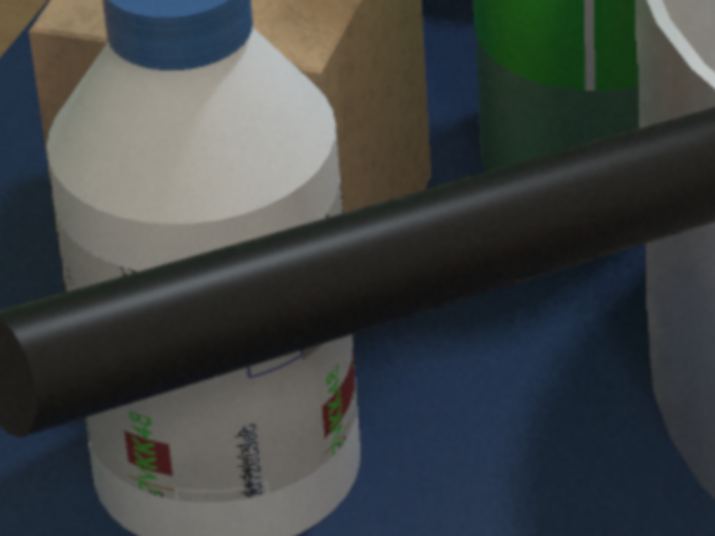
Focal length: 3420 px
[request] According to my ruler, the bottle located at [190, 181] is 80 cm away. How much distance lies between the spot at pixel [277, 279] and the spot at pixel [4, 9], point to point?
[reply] Approximately 182.2 cm
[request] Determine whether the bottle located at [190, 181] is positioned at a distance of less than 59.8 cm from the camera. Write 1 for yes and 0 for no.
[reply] 0
